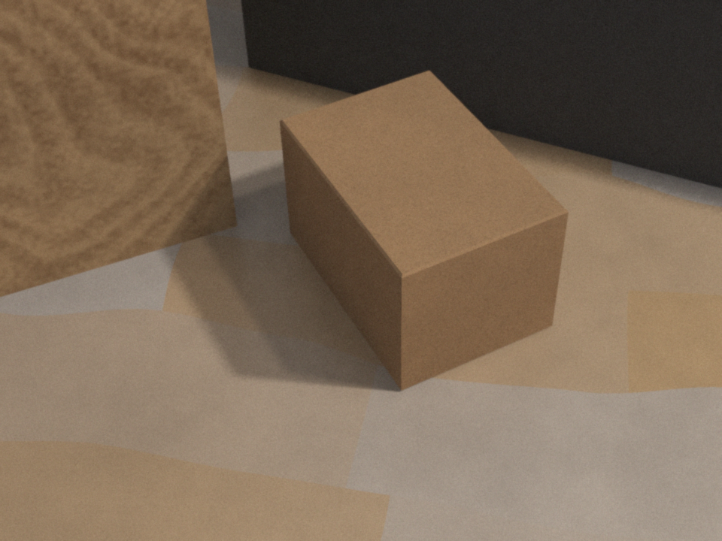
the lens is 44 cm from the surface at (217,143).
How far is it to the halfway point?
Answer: 22 cm
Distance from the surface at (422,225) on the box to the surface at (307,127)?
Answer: 6.8 cm
